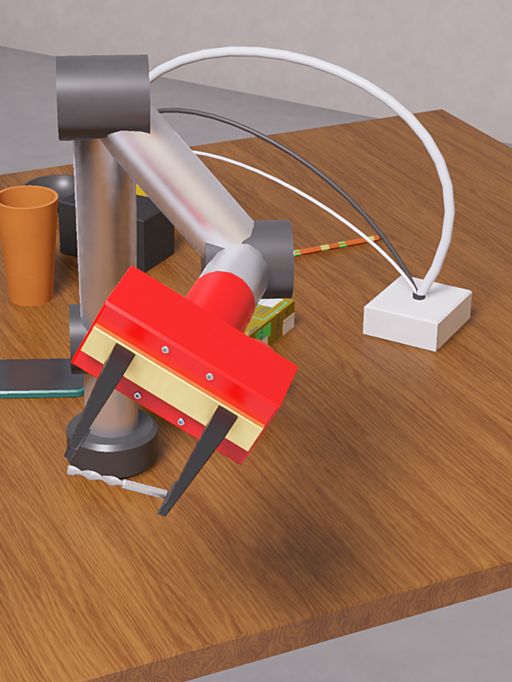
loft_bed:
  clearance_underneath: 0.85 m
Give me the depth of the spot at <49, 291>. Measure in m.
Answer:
1.76 m
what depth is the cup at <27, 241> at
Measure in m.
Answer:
1.72 m
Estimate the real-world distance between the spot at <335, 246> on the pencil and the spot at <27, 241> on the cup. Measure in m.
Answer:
0.37 m
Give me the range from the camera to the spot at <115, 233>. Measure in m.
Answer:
1.29 m
